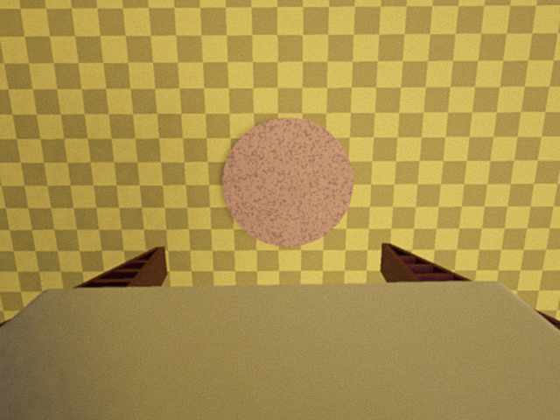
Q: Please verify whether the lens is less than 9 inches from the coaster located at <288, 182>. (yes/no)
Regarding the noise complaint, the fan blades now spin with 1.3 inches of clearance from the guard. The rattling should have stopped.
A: No.
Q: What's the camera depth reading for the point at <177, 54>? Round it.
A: Around 10 inches.
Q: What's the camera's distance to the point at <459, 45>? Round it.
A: Around 10 inches.
